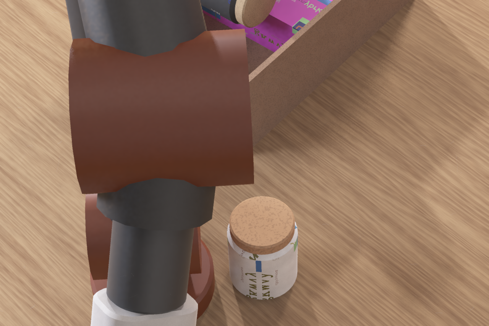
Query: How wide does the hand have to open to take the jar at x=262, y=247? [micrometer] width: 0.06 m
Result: 0.06 m
